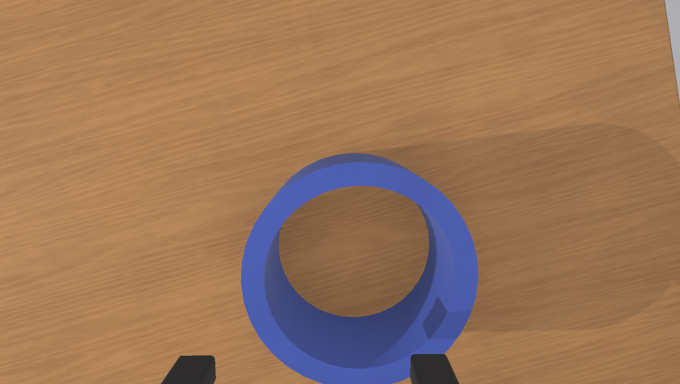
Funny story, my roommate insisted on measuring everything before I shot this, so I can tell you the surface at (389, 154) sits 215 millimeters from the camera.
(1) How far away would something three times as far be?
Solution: 645 millimeters
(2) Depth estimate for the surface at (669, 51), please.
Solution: 209 millimeters
